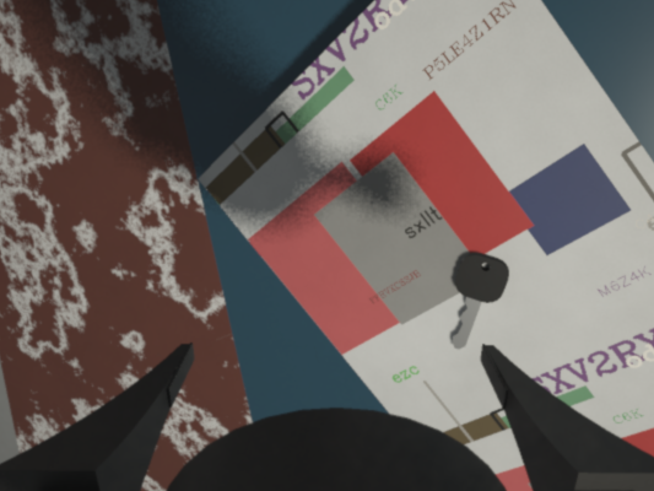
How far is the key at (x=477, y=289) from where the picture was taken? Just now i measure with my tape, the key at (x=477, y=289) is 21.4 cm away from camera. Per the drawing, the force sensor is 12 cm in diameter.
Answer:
21.4 cm
